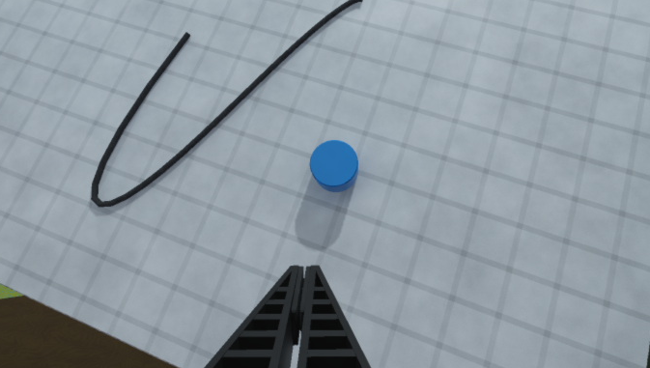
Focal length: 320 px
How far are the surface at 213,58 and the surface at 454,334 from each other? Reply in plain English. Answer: Measured point to point, the surface at 213,58 and the surface at 454,334 are 38.1 centimetres apart.
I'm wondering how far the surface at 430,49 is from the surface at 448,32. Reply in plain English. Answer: The segment joining the surface at 448,32 and the surface at 430,49 has a length of 3 centimetres.
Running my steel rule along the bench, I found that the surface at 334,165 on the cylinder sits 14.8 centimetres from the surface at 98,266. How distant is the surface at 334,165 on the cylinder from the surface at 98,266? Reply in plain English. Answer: A straight line from the surface at 334,165 on the cylinder to the surface at 98,266 would be 14.8 centimetres long.
